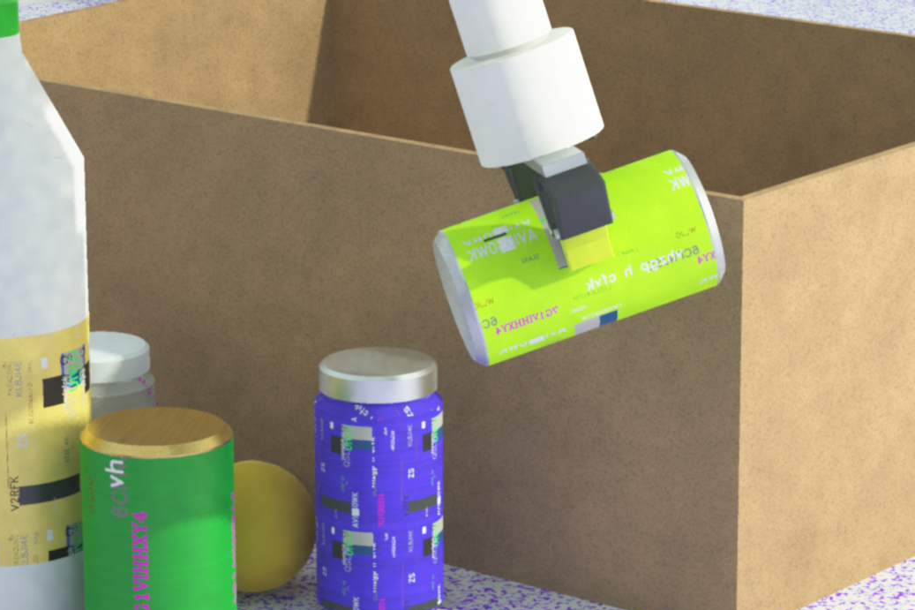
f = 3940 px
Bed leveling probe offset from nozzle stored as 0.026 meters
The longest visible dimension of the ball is 0.06 meters.
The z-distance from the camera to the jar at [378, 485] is 1.93 meters.
